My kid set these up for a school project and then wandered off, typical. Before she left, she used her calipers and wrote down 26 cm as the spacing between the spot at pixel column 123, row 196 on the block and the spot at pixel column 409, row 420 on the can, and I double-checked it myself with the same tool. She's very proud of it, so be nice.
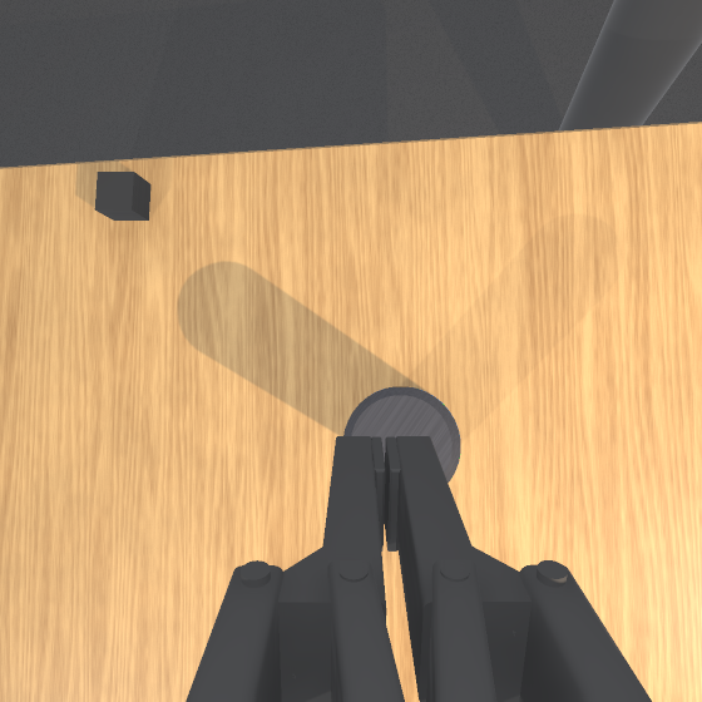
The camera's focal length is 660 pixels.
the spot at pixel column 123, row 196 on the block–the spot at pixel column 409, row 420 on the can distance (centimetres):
26
